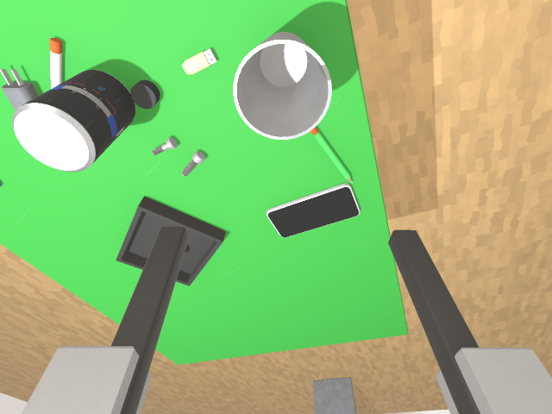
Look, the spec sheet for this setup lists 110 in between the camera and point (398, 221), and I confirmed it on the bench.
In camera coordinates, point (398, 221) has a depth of 110 in.
